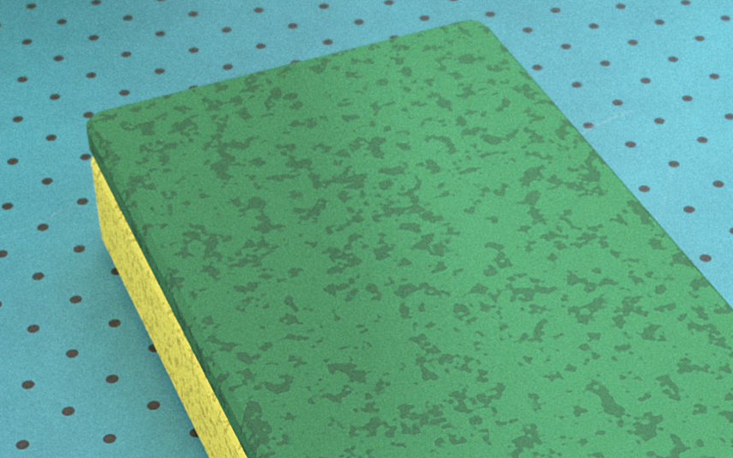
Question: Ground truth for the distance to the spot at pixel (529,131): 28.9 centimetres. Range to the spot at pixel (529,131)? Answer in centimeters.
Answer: 28.9

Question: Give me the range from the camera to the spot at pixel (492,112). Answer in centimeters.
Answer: 29.3

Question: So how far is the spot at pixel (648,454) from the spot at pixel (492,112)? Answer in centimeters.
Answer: 7.5

